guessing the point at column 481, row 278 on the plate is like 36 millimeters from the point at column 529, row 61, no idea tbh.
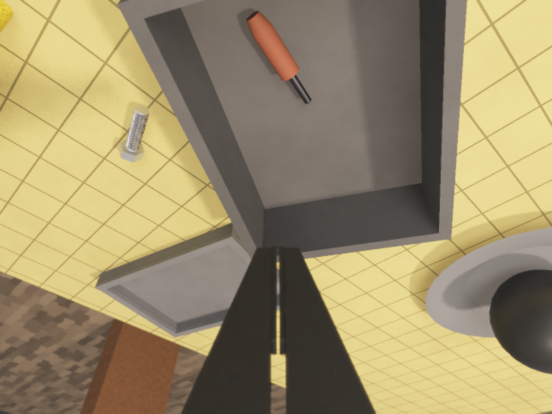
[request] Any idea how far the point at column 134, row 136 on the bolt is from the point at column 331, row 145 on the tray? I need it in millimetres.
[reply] 111 millimeters.
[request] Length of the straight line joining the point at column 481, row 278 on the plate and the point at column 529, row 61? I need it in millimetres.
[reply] 180 millimeters.
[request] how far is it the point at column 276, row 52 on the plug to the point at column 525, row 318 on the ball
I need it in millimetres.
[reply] 236 millimeters.
